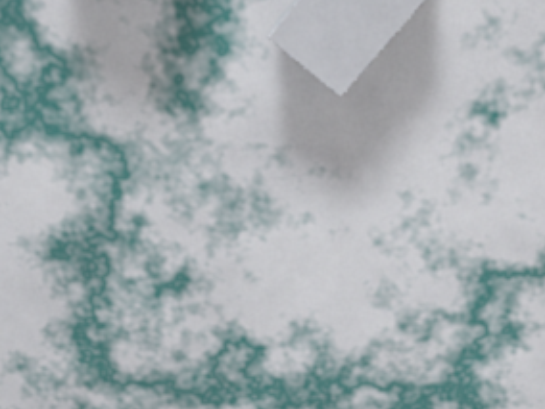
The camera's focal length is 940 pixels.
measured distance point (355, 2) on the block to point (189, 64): 2.9 in.
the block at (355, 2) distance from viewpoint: 12.3 in.
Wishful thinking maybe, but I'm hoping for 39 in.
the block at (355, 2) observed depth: 12.3 in.
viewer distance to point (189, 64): 13.9 in.
